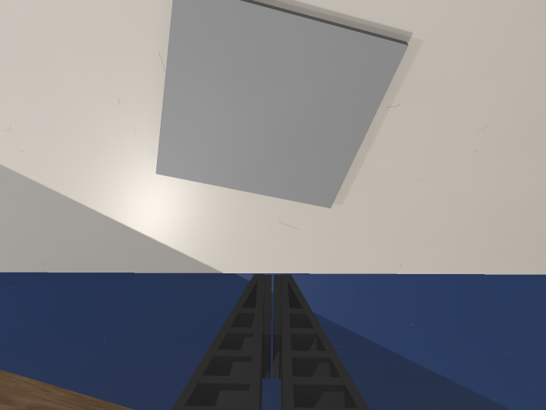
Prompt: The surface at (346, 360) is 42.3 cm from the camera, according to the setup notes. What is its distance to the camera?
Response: No need to estimate: it's 42.3 cm.

